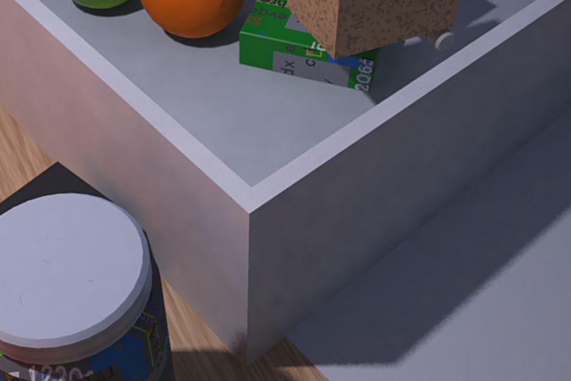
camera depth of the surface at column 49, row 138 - 42 cm
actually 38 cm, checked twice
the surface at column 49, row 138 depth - 38 cm
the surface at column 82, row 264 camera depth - 22 cm
